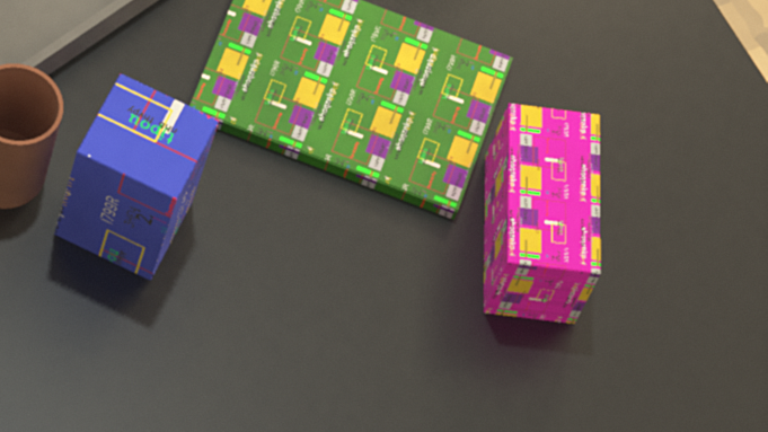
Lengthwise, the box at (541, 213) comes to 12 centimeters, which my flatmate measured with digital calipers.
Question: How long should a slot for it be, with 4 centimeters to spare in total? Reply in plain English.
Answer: That comes to 16 centimeters.

